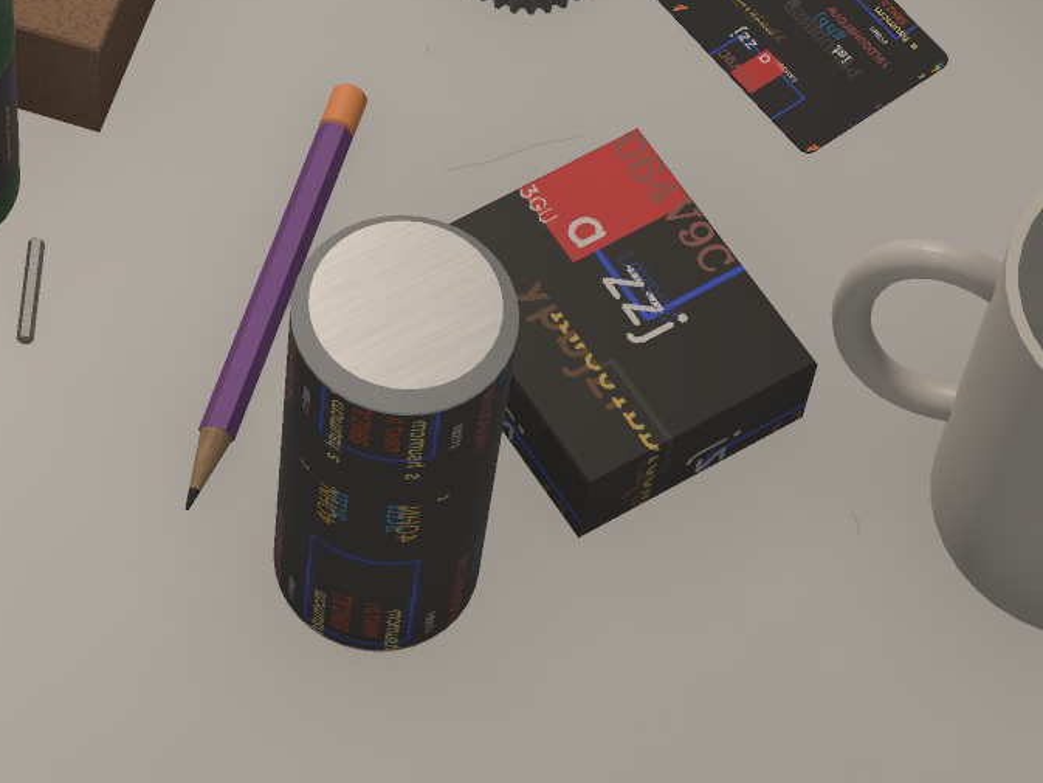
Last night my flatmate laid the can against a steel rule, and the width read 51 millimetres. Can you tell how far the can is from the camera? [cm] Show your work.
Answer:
True span = 5.1 cm (your figure)
Opposite edges: (283, 425), (500, 441)
Apparent span = sqrt((500 - 283)^2 + (441 - 425)^2) = 218 px
Focal length: about 4100 px
Distance = focal length * true span / apparent span = 4100 * 5.1 / 218 = 95.9 cm
